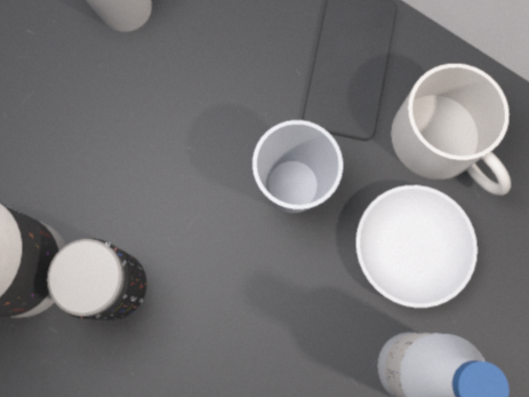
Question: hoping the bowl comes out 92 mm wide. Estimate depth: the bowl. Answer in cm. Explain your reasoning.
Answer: Physical size ≈ 10.7 cm
Opposite edges: (372, 202), (459, 289)
Size in pixels = √((459 - 372)² + (289 - 202)²) = 123 px
Focal length ≈ 770 px
Distance from the camera = focal length · physical size / size in pixels = 770 · 10.7 / 123 = 67.0 cm
